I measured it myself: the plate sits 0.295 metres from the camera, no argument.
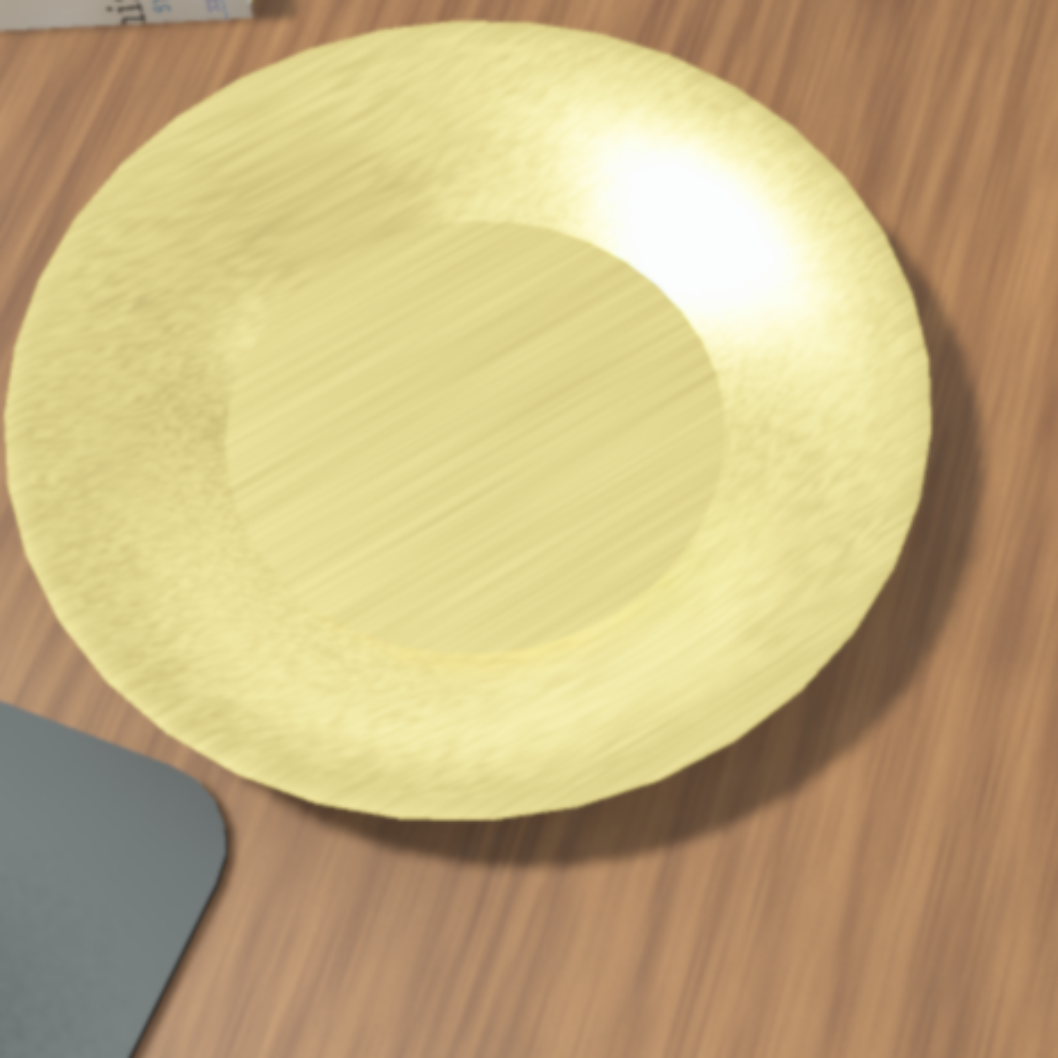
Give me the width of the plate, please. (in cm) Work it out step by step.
Depth ≈ 29.5 cm (from the question)
Endpoints: (5, 420), (929, 420)
Size in pixels = 929 − 5 = 924 px
Focal length ≈ 2360 px
Physical size = depth × size in pixels / focal length = 29.5 × 924 / 2360 = 11.6 cm
